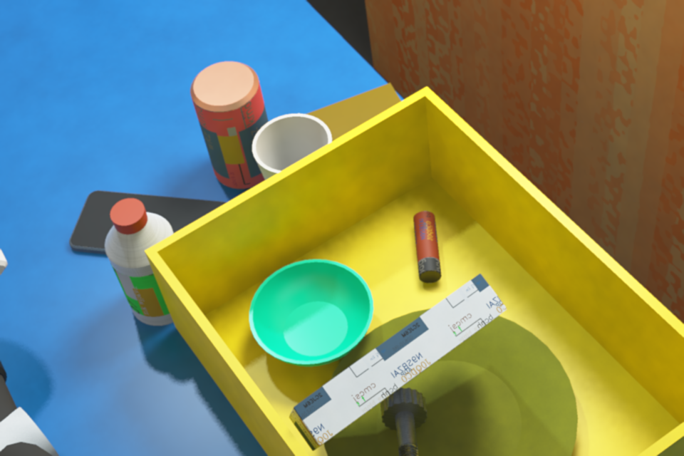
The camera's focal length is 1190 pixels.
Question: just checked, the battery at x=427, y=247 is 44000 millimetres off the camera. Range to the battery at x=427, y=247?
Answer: I think there's been a mix-up: it looks like 1107 millimetres, not 44000 millimetres.

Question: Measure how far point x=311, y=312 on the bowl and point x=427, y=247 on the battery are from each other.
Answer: It comes to 123 millimetres.

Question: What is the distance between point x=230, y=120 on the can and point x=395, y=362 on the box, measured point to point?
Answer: They're about 331 millimetres apart.

